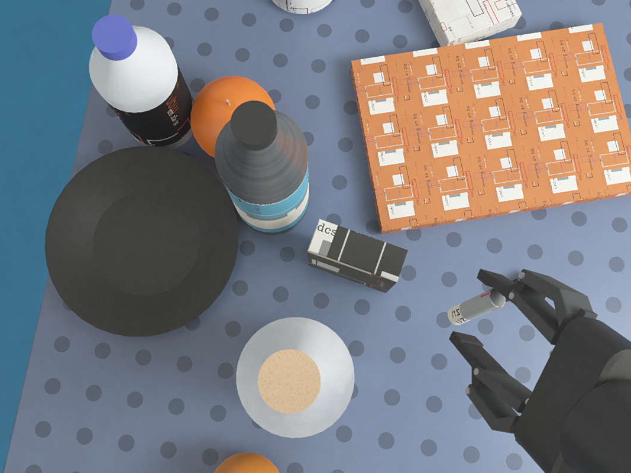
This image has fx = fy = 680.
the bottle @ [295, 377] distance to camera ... 32.4 centimeters
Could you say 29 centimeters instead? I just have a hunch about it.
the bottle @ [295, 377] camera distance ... 32.4 centimeters
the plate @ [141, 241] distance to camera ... 63.7 centimeters
